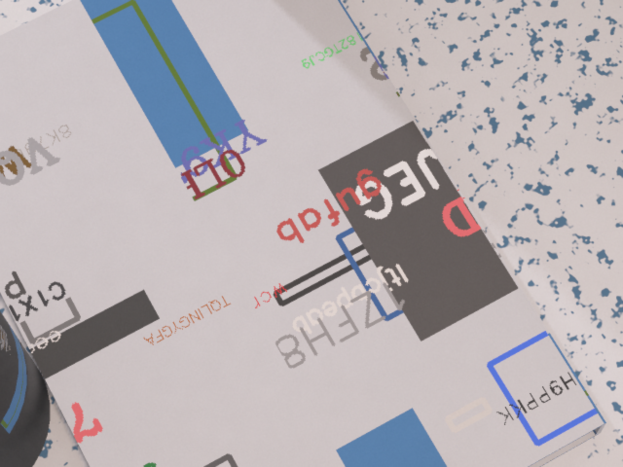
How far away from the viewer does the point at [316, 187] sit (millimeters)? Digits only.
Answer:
559
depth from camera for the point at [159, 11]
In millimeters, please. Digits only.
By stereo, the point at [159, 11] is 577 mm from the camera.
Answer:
577
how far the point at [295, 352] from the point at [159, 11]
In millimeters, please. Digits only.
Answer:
130
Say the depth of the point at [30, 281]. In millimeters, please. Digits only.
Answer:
545
